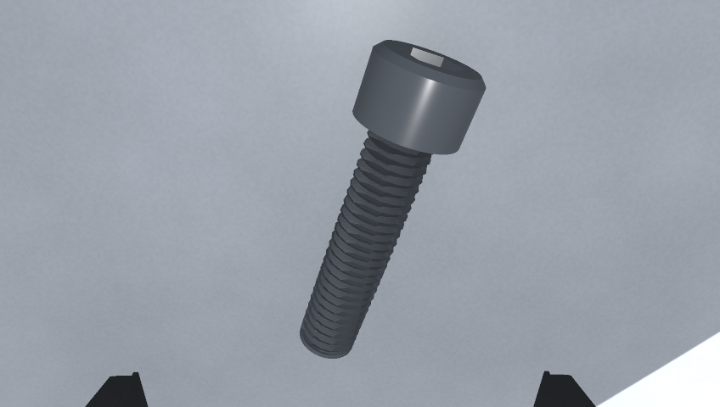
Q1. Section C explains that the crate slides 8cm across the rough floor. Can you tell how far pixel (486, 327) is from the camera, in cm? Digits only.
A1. 11.4

